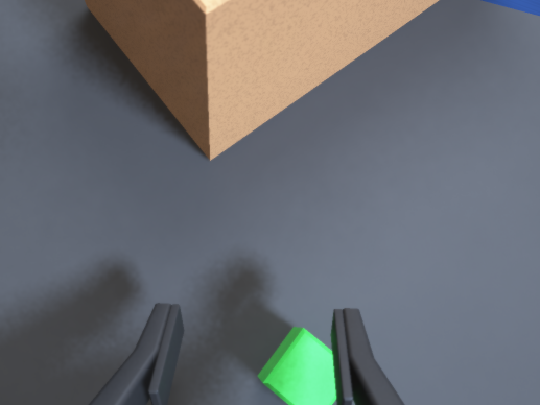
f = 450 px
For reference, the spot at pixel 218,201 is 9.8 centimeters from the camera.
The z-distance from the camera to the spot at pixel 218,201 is 9.8 centimeters.
